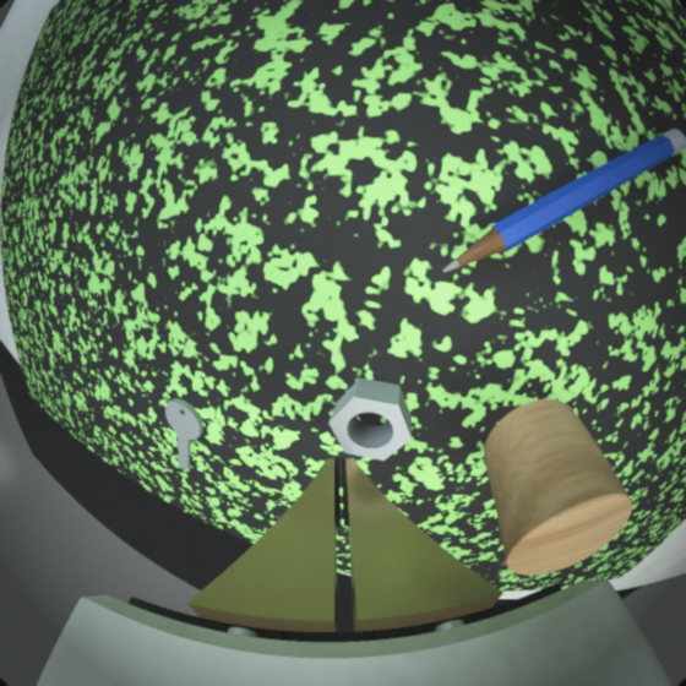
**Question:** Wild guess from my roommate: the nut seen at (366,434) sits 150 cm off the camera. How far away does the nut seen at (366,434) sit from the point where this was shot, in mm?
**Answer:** 111 millimetres

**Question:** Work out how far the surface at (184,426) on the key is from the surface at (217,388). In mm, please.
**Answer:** 37 millimetres

